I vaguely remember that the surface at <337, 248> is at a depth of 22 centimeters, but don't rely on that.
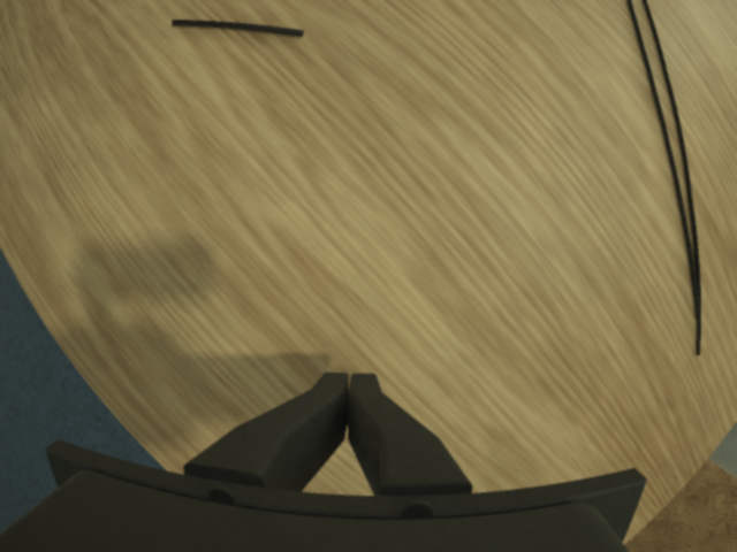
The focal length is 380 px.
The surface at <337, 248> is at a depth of 16 centimeters.
